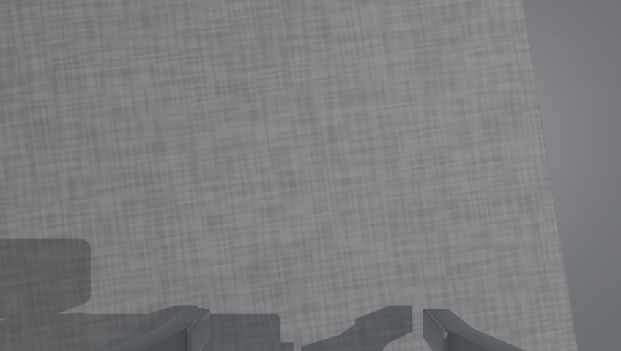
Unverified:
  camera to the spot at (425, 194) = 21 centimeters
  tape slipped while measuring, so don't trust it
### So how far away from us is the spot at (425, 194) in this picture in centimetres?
Maybe 16.3 centimeters.

